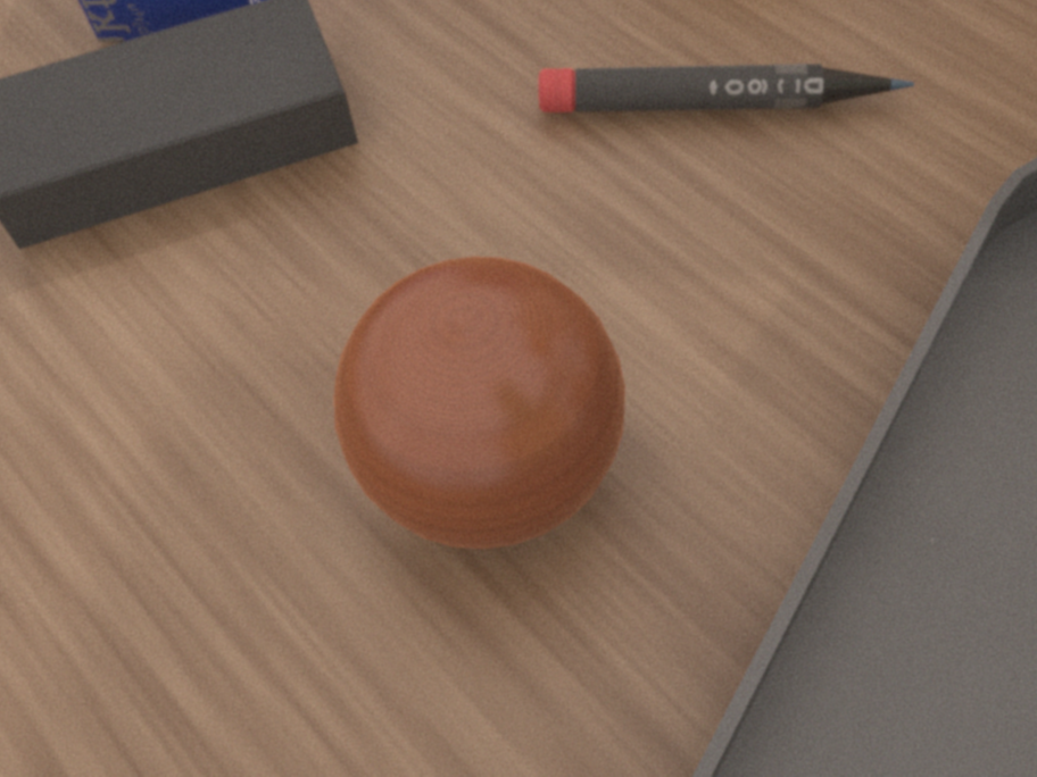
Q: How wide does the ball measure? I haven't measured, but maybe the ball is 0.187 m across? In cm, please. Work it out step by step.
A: Depth ≈ 21.3 cm
Edges: (334, 402), (624, 402)
Span in pixels = 624 − 334 = 290 px
Focal length ≈ 1150 px
Actual span = depth × span in pixels ÷ focal length = 21.3 × 290 ÷ 1150 = 5.4 cm
